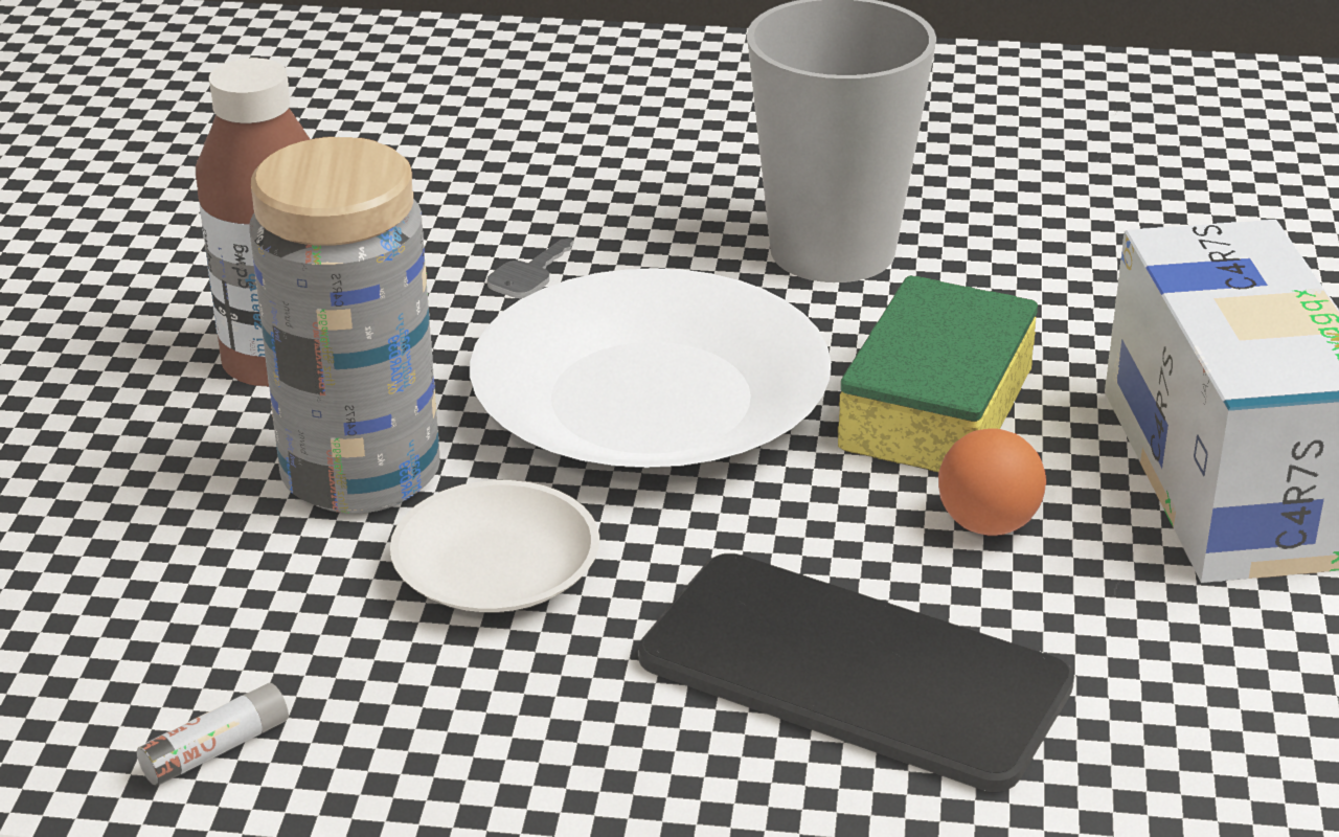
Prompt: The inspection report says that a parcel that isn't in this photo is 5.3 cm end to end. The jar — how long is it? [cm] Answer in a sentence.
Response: The overall length of the jar works out to 14.1 cm.

